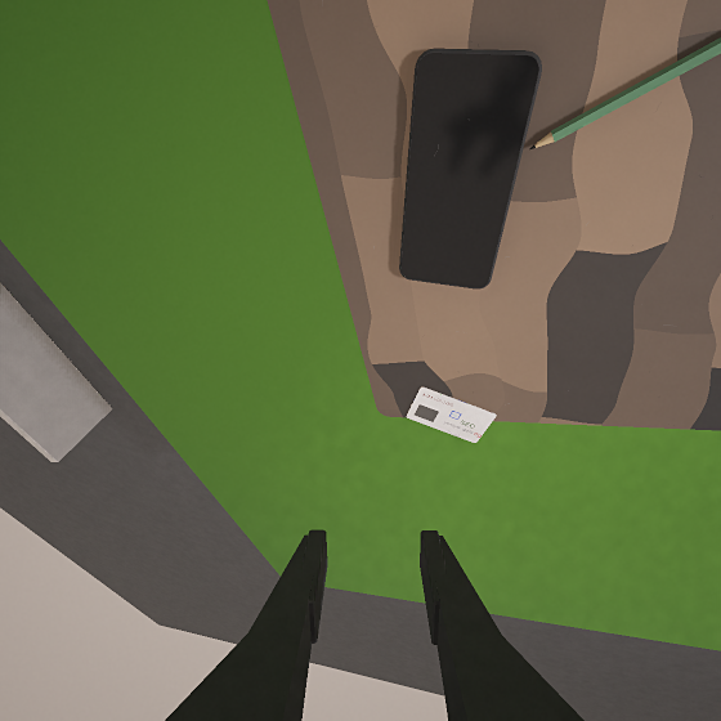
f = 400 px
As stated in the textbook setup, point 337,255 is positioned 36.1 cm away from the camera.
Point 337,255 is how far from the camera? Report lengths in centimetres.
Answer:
36.1 cm from the camera.
